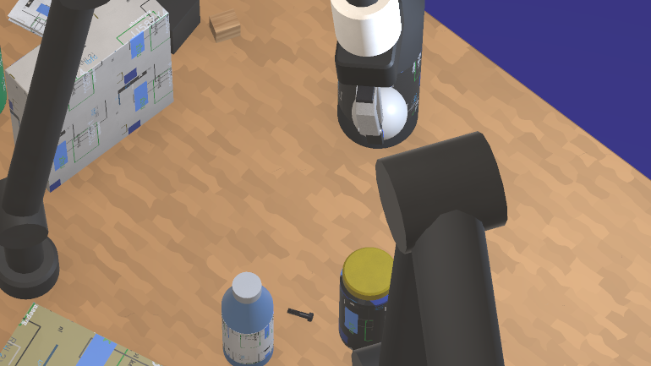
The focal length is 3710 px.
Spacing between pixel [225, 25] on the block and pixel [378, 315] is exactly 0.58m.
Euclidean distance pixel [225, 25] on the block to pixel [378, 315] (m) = 0.58
